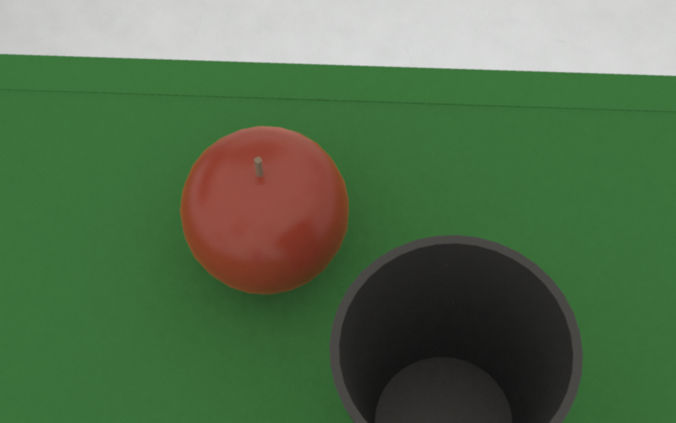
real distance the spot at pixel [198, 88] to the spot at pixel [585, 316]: 180mm
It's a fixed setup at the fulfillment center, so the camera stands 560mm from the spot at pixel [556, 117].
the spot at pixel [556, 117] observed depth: 560mm
